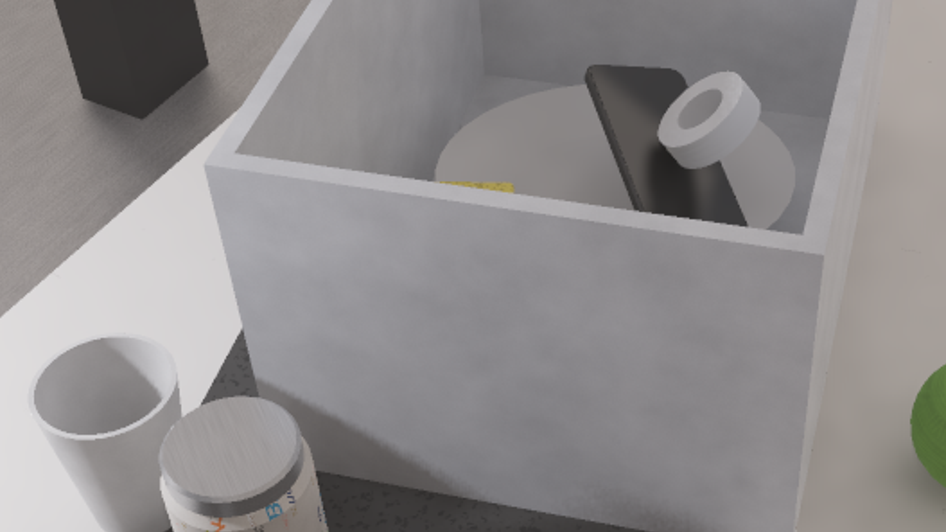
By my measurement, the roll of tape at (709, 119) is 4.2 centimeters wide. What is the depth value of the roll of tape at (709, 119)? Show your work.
Actual size ≈ 4.2 cm (as stated)
Opposite edges: (673, 156), (745, 84)
Apparent size = sqrt((745 - 673)^2 + (156 - 84)^2) = 102 px
Focal length ≈ 1600 px
Depth = focal length * actual size / apparent size = 1600 * 4.2 / 102 = 65.9 cm
